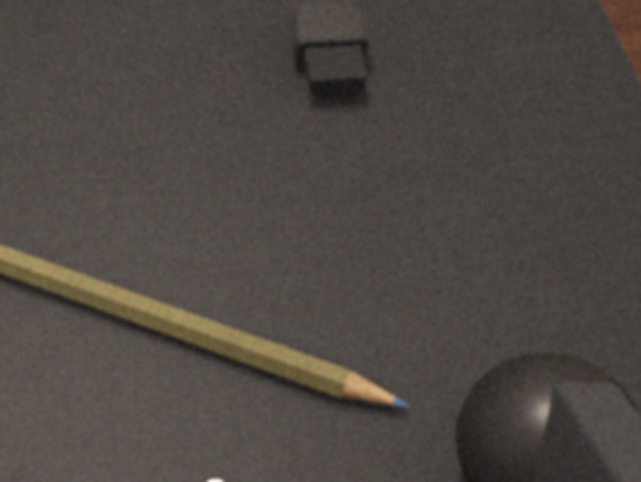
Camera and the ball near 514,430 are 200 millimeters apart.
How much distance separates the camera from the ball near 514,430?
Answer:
200 millimeters
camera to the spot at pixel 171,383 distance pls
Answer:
237 millimeters
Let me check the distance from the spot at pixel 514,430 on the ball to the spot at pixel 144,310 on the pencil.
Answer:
98 millimeters
